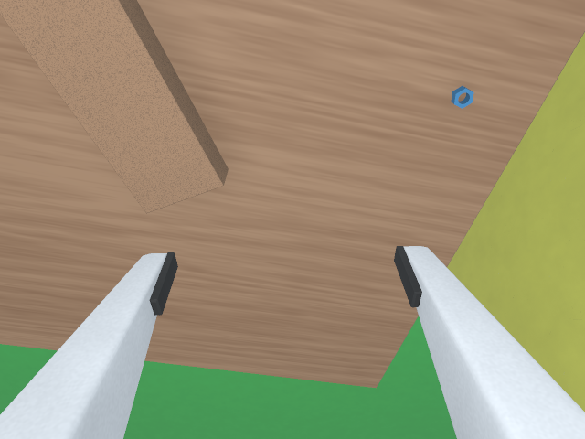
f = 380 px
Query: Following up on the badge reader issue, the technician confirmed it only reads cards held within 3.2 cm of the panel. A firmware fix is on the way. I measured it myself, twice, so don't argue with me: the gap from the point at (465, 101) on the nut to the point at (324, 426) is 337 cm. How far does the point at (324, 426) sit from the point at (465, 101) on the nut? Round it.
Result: 337 cm.
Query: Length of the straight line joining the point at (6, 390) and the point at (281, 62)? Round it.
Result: 358 cm.
